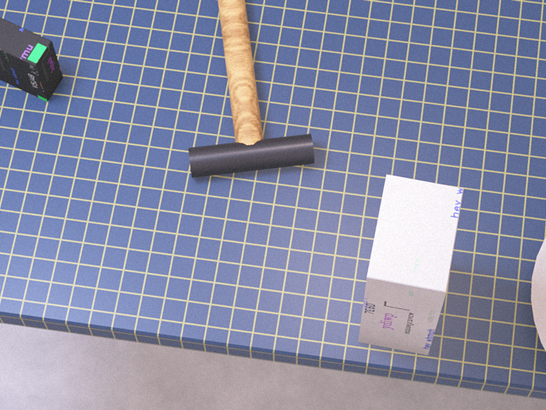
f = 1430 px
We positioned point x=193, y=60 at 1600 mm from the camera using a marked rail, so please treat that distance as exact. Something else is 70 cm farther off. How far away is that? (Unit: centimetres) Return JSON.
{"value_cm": 230}
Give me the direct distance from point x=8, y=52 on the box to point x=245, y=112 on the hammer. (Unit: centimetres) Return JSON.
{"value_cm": 26}
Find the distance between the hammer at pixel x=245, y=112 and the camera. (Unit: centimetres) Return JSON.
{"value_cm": 154}
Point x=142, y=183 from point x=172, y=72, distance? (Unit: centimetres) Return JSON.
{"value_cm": 14}
